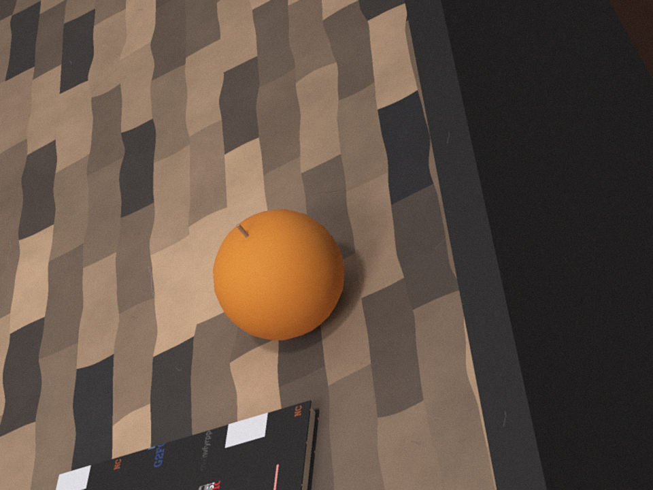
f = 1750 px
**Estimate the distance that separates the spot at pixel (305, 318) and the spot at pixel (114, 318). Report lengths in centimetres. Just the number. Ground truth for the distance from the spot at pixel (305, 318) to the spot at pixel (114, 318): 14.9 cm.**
14.9

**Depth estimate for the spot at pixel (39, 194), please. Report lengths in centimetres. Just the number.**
101.2

